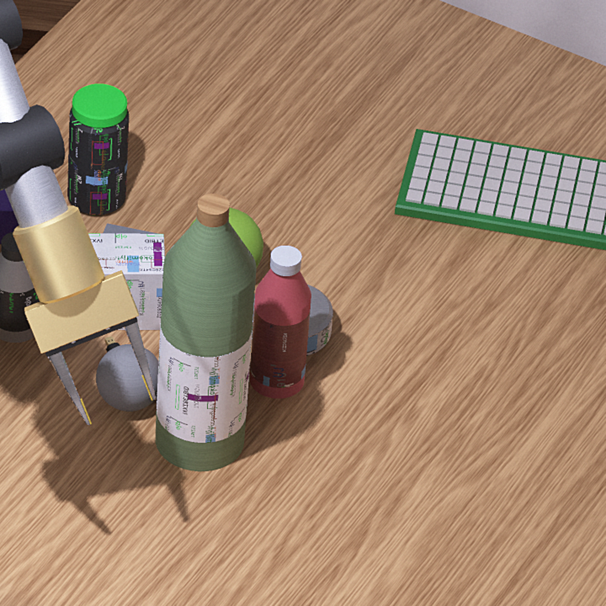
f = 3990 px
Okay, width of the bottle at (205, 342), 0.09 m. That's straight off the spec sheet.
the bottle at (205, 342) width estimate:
0.09 m.
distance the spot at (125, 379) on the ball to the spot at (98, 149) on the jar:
0.31 m.
